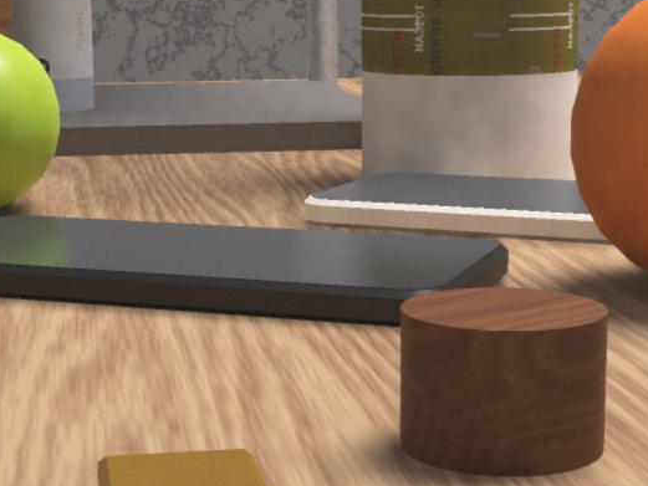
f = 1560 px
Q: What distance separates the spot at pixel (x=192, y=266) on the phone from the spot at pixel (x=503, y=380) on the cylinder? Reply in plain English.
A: A straight line from the spot at pixel (x=192, y=266) on the phone to the spot at pixel (x=503, y=380) on the cylinder would be 13.9 cm long.
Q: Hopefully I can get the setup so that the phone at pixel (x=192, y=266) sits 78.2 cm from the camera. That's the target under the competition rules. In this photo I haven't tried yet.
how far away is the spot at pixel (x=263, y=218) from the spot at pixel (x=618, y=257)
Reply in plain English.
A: In the real scene, the spot at pixel (x=618, y=257) and the spot at pixel (x=263, y=218) are separated by 11.9 cm, point to point.
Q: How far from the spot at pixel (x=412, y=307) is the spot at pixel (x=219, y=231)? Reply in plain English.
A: Measured in 3D, the distance from the spot at pixel (x=219, y=231) to the spot at pixel (x=412, y=307) is 16.6 cm.
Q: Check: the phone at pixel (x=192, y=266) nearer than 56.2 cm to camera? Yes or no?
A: yes
